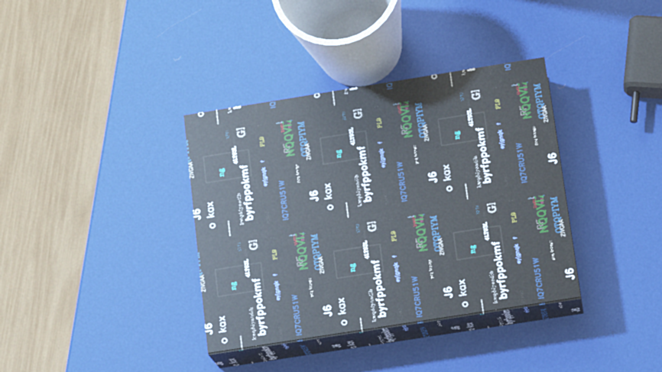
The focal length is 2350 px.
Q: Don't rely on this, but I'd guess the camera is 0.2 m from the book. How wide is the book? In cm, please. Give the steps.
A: Distance ≈ 132.3 cm
Edges: (358, 87), (396, 340)
Size in pixels = sqrt((396 - 358)^2 + (340 - 87)^2) = 256 px
True size = distance * size in pixels / focal length = 132.3 * 256 / 2350 = 14.4 cm
